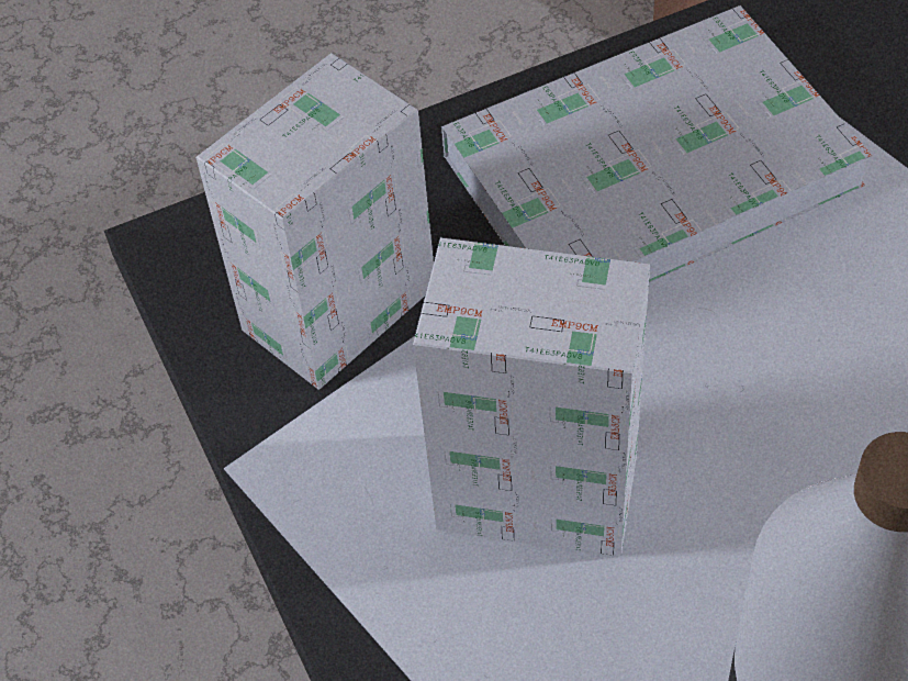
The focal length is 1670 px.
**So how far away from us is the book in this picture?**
Approximately 101.9 centimeters

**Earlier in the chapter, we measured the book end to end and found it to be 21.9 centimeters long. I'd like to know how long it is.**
21.9 centimeters

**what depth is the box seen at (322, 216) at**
Approximately 85.3 centimeters

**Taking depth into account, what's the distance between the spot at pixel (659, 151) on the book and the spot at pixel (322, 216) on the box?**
Approximately 24.8 centimeters

